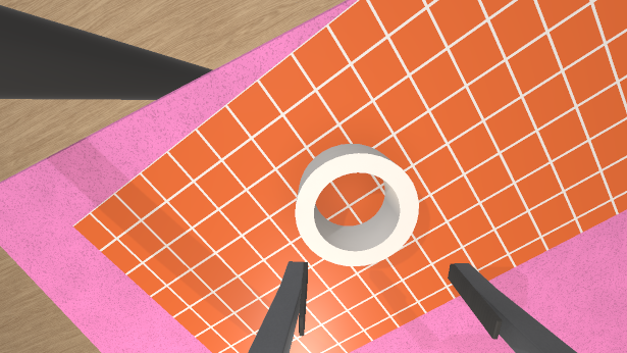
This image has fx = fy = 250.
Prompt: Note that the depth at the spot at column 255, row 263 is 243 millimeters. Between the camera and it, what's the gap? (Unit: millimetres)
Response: 243 millimeters

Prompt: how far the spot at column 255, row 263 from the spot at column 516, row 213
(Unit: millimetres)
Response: 249 millimeters

